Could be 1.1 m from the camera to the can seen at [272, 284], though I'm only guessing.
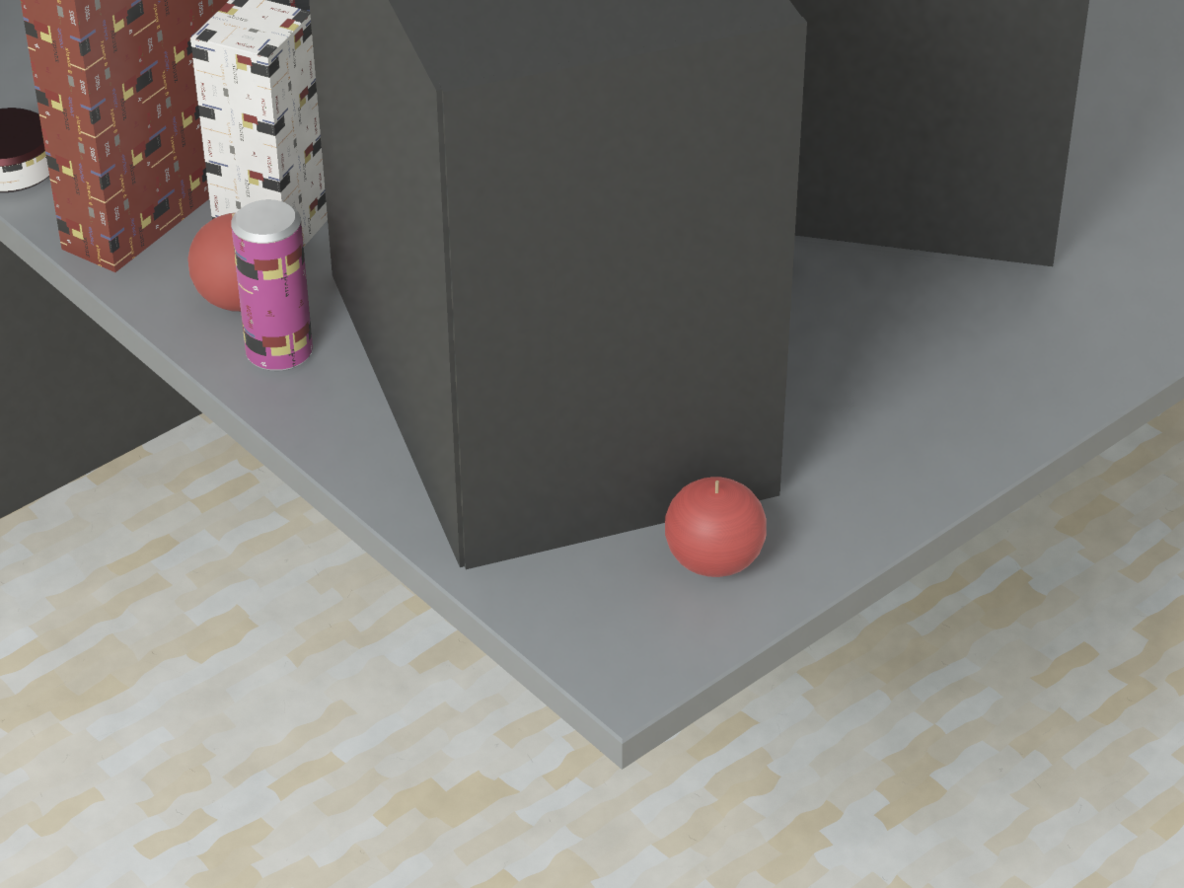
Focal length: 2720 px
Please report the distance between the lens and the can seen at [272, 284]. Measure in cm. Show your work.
Physical size ≈ 5.1 cm
Opposite edges: (239, 289), (306, 281)
Apparent size = √((306 - 239)² + (289 - 281)²) = 67 px
Depth = focal length · physical size / apparent size = 2720 · 5.1 / 67 = 207.0 cm
